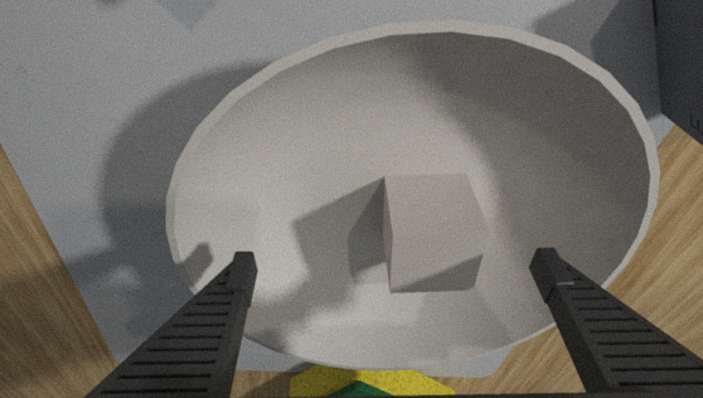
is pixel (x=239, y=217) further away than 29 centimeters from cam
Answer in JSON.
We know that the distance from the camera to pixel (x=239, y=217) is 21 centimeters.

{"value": false}

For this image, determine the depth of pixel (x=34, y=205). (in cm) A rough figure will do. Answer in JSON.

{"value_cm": 23}

